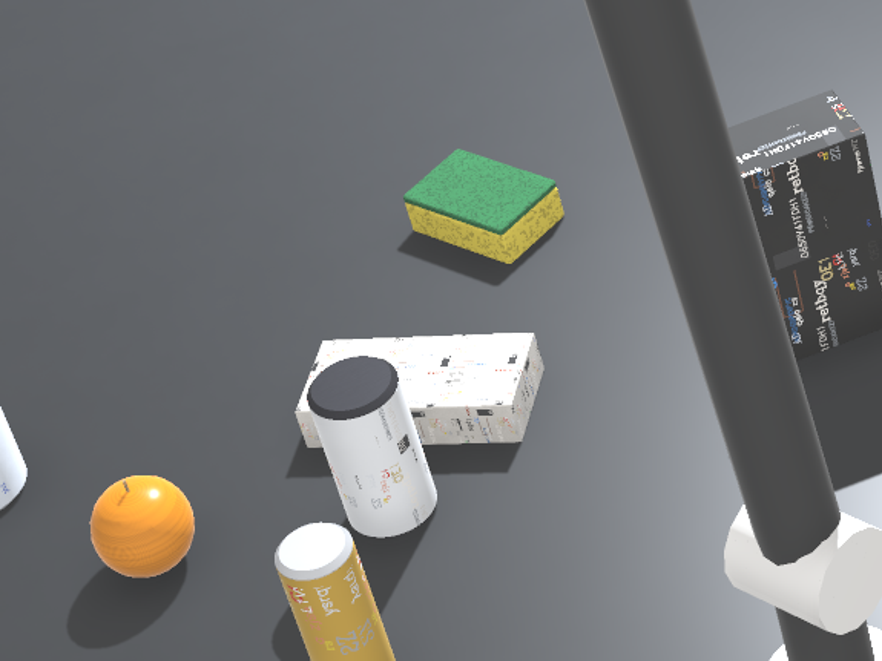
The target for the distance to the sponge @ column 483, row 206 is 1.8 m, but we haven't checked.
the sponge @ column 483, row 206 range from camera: 2.5 m
